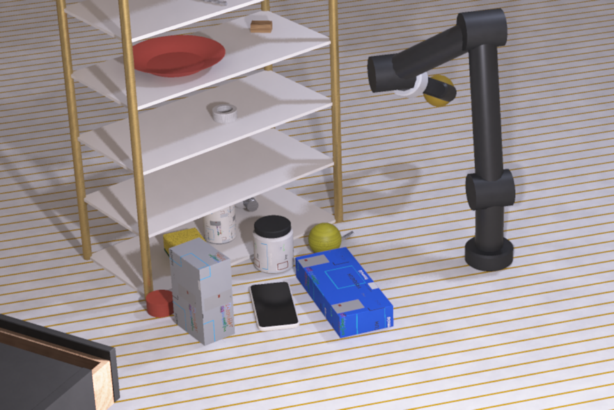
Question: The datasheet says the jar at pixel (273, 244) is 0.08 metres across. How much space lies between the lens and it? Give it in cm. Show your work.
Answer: True size ≈ 8.0 cm, as given
Opposite edges: (253, 245), (293, 243)
Apparent size = √((293 − 253)² + (245 − 243)²) = 40 px
Focal length ≈ 1720 px
Distance from the camera = focal length × true size / apparent size = 1720 × 8.0 / 40 = 344.0 cm
